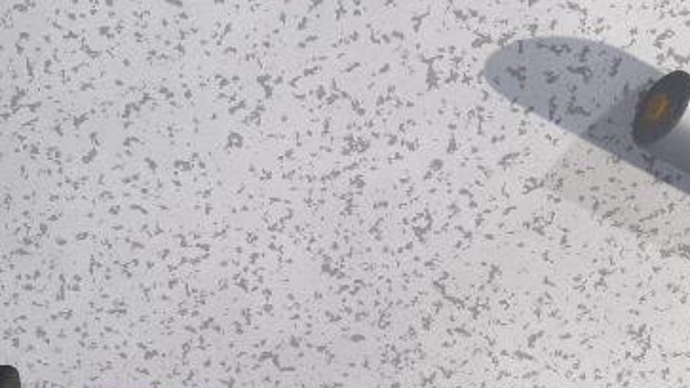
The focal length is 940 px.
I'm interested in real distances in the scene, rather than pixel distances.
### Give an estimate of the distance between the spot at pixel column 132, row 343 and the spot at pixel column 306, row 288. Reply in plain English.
I'd say 46 millimeters.

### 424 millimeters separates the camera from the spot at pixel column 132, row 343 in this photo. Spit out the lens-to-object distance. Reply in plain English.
Using the given value, 424 millimeters.

